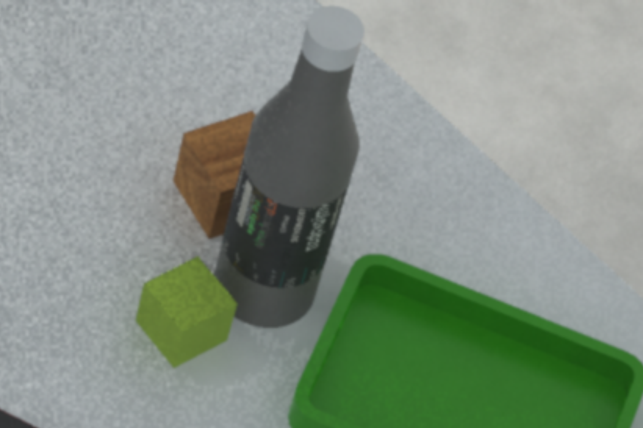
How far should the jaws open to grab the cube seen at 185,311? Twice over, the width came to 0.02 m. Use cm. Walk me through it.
Real size = 2.0 cm (given)
No estimate is needed, so the answer is 2.0 cm.
